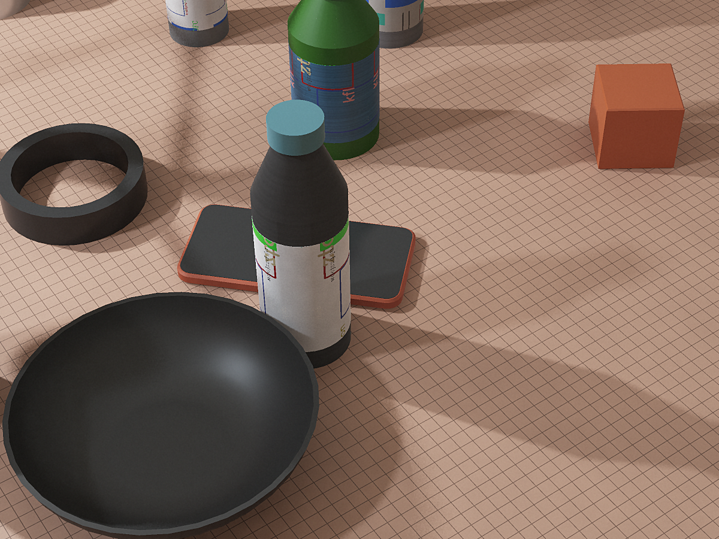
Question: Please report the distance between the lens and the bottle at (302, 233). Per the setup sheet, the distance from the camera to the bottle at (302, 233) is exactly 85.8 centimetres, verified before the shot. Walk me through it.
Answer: Distance from the camera = 85.8 cm (as stated)
There's nothing to calculate: the depth is 85.8 cm.
